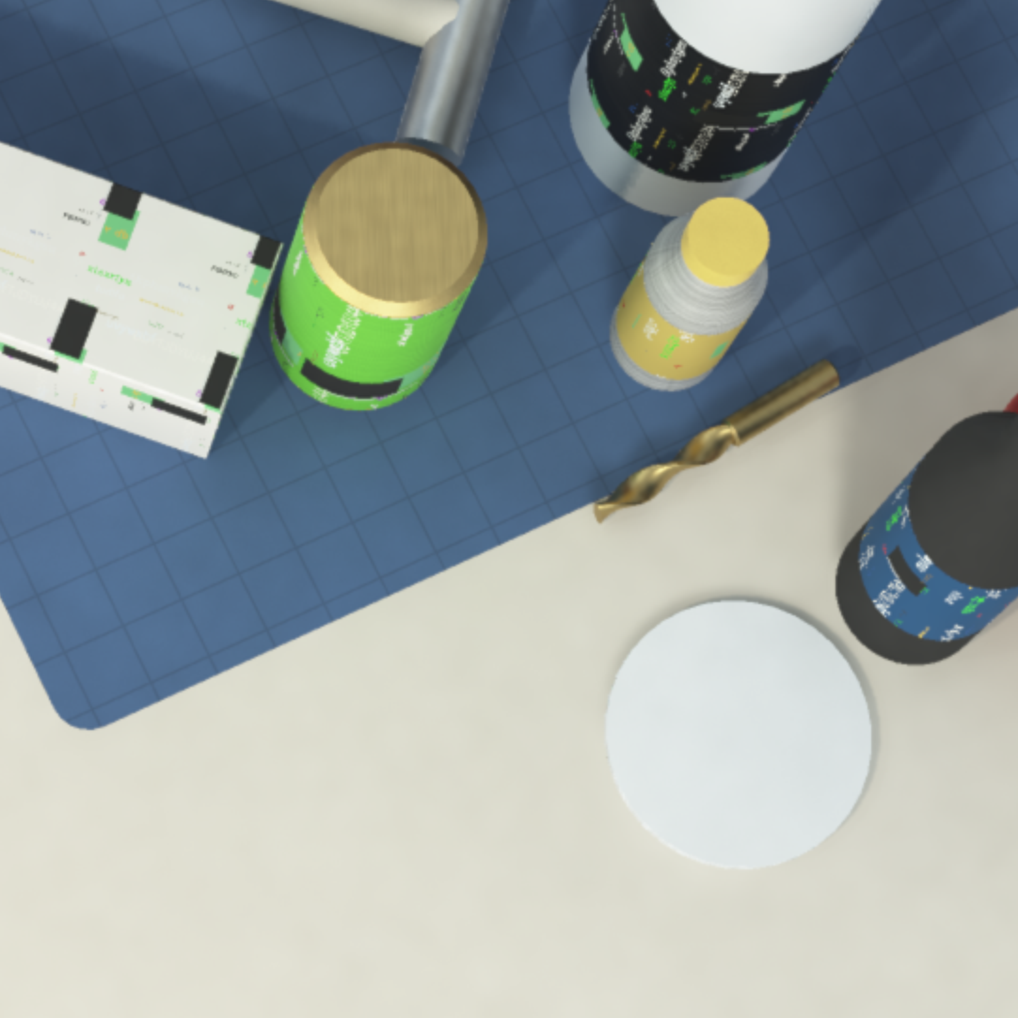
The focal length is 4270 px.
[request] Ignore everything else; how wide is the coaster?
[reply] 0.3 ft.
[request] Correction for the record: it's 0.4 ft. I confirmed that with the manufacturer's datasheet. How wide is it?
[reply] 0.4 ft.
